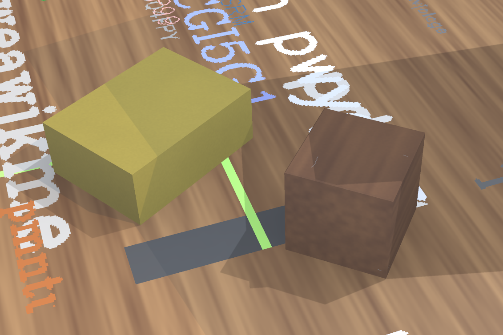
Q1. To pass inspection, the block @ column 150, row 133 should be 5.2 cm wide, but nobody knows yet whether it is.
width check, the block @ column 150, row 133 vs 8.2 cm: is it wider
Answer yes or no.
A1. no

